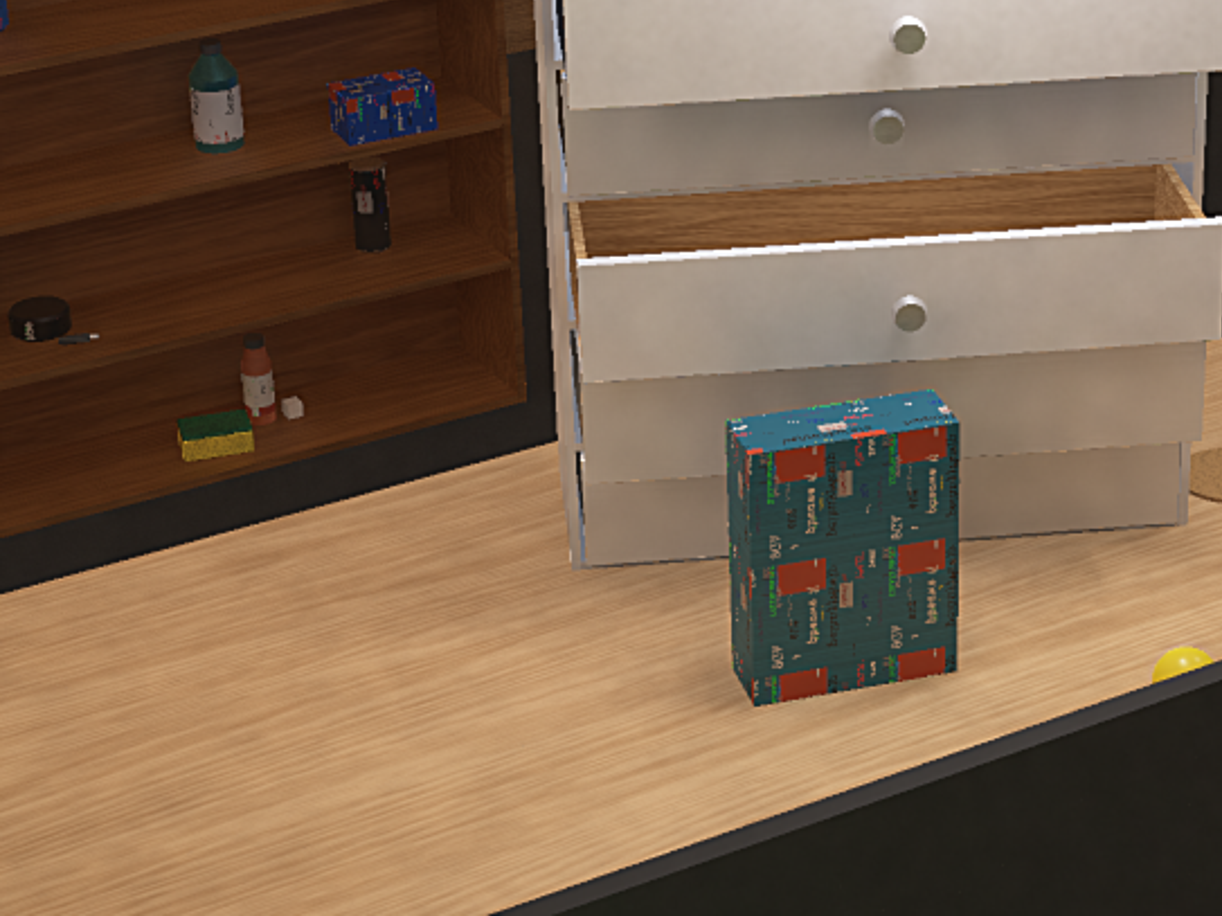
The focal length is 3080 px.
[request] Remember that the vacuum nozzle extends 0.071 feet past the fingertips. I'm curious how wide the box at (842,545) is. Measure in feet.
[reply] 0.6
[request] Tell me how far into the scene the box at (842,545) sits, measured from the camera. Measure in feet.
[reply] 7.7
